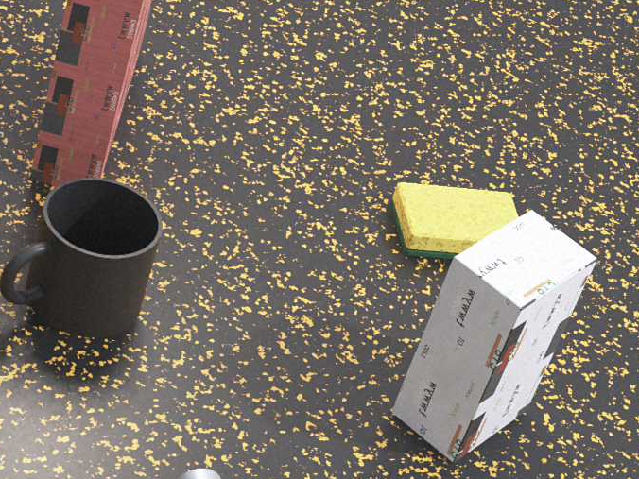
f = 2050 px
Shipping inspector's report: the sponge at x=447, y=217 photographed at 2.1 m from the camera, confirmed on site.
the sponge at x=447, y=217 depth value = 2.1 m
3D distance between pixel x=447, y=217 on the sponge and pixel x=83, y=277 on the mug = 0.4 m
